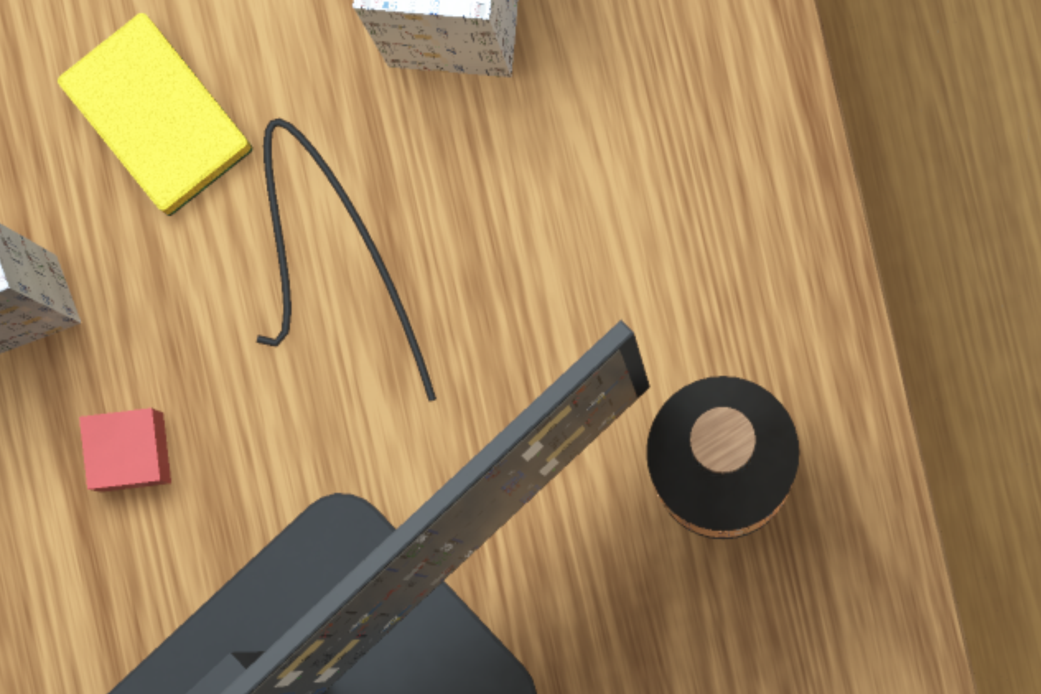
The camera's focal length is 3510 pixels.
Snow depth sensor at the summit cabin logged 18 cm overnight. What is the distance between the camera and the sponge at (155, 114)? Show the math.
Real span ≈ 9.7 cm
Opposite edges: (99, 44), (210, 183)
Apparent span = √((210 - 99)² + (183 - 44)²) = 178 px
Depth = focal length · real span / apparent span = 3510 · 9.7 / 178 = 191.3 cm
